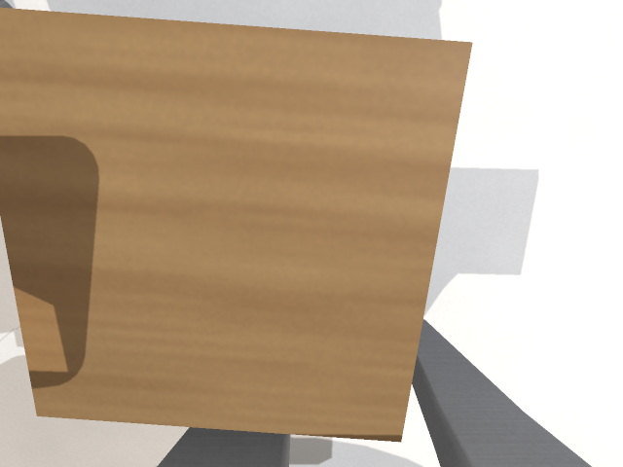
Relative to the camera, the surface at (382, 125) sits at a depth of 4.1 cm.
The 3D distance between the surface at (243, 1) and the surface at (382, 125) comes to 5.8 cm.
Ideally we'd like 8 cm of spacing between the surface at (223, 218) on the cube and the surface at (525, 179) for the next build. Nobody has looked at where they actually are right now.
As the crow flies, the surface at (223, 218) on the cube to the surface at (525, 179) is 7.6 cm.
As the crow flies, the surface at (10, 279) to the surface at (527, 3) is 13.5 cm.
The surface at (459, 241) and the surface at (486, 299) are 1.7 cm apart.
